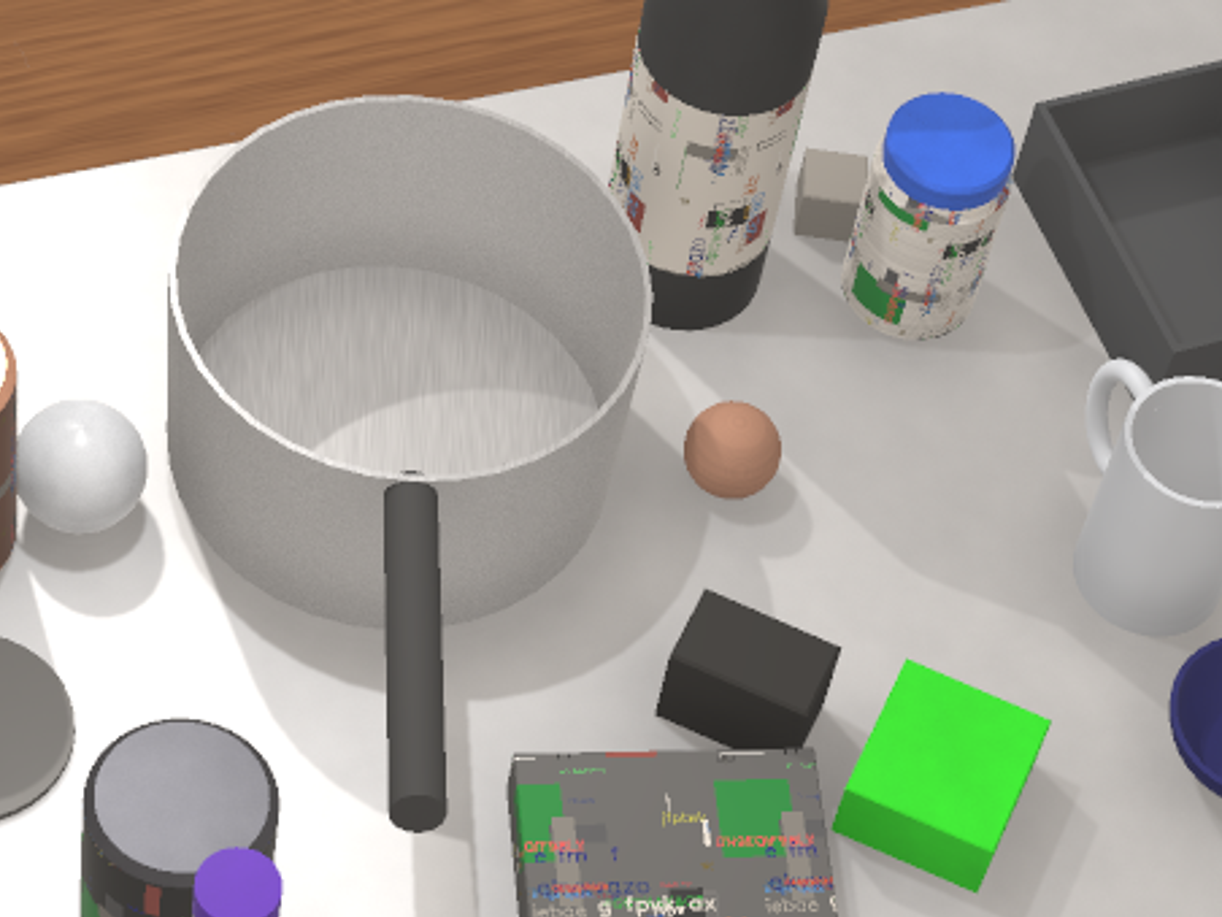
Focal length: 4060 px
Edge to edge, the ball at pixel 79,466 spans 5cm.
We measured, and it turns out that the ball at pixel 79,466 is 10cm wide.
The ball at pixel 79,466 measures 10cm across.
